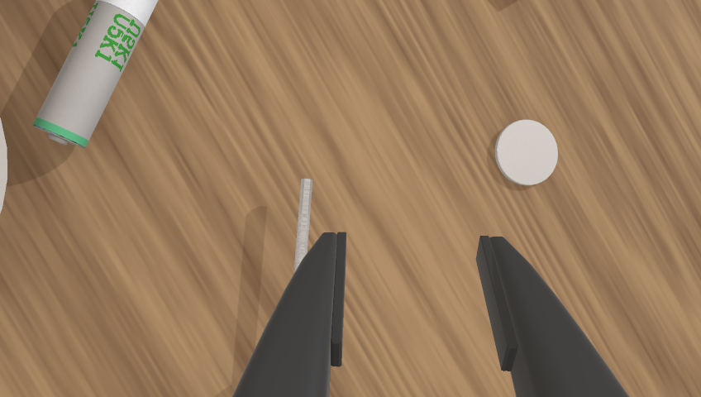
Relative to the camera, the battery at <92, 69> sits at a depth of 16.1 centimeters.
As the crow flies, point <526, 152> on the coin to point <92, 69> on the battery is 13.3 centimeters.
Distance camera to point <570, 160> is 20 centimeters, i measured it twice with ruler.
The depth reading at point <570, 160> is 20 centimeters.
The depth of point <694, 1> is 21.3 centimeters.
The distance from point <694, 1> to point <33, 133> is 22.3 centimeters.
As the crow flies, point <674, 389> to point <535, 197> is 8.1 centimeters.
